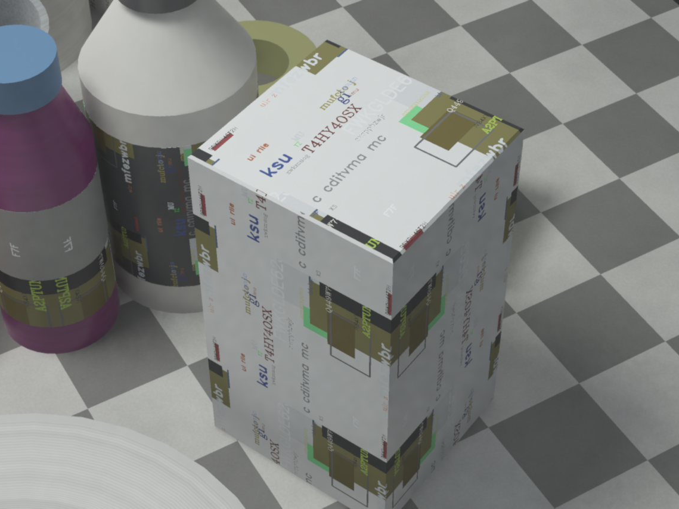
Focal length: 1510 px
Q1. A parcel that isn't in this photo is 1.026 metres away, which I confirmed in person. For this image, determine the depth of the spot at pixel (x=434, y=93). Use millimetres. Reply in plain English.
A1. Around 458 mm.

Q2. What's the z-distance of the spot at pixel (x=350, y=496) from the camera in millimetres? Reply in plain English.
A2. About 503 mm from the camera.

